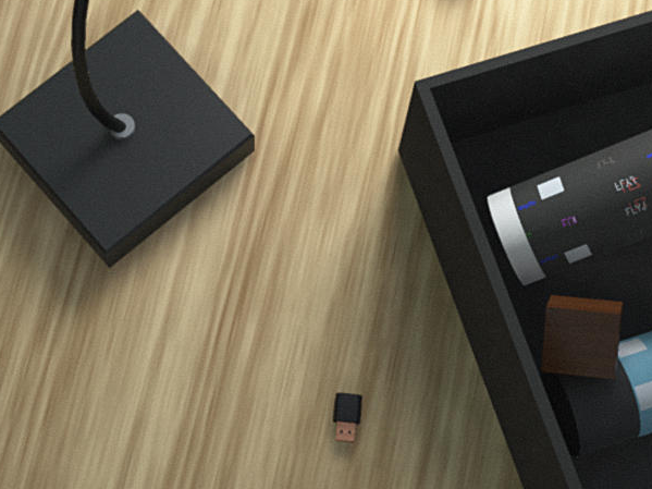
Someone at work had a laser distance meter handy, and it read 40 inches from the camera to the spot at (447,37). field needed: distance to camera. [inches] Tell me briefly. You said it's 40 inches.
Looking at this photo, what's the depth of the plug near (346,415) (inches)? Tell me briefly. That's 36.8 inches.
